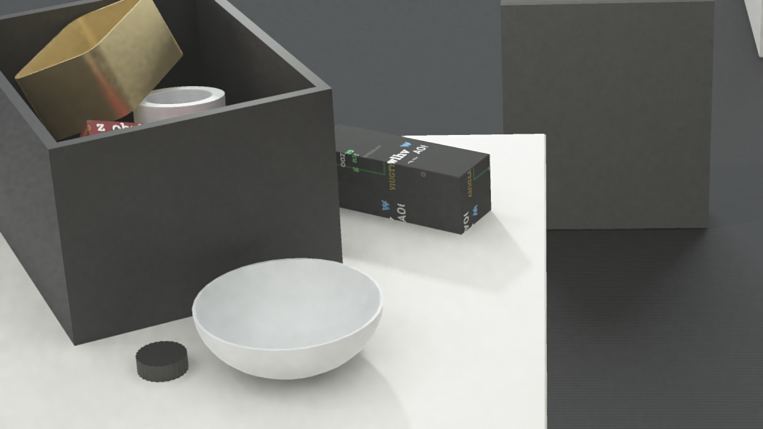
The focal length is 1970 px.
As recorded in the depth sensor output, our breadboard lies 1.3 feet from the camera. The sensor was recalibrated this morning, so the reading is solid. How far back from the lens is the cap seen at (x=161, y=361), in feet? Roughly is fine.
6
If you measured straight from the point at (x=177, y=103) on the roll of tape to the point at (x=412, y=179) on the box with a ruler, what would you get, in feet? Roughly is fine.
1
